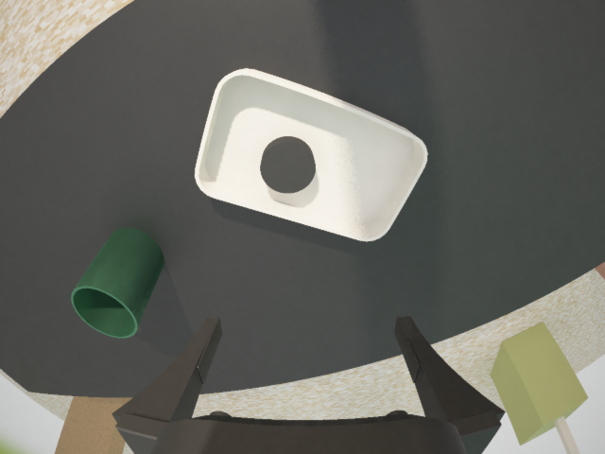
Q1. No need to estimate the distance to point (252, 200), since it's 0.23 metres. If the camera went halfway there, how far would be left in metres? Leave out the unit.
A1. 0.115

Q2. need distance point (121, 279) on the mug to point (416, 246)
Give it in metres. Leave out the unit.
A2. 0.265

